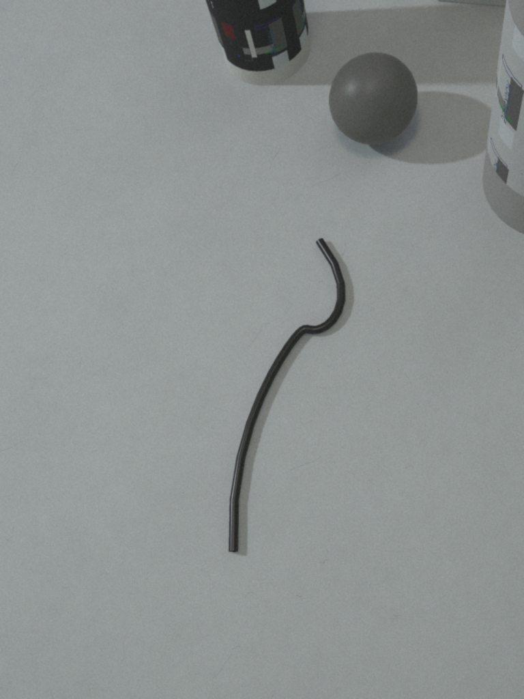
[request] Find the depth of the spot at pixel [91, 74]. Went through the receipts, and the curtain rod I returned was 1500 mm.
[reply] 602 mm
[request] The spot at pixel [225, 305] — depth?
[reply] 514 mm
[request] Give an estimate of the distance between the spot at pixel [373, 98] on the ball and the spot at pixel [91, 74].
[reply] 234 mm
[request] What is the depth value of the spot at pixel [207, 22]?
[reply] 599 mm
